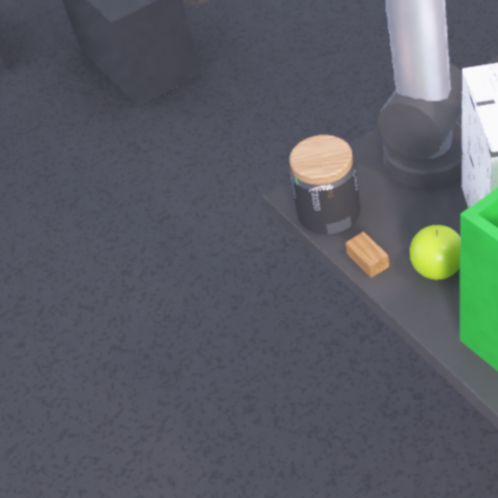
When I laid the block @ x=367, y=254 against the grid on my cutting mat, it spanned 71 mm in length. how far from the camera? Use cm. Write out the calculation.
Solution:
Real span = 7.1 cm (your figure)
Endpoints: (352, 239), (382, 269)
Span in pixels = √((382 − 352)² + (269 − 239)²) = 42 px
Focal length ≈ 910 px
Distance = focal length × real span ÷ span in pixels = 910 × 7.1 ÷ 42 = 153.8 cm
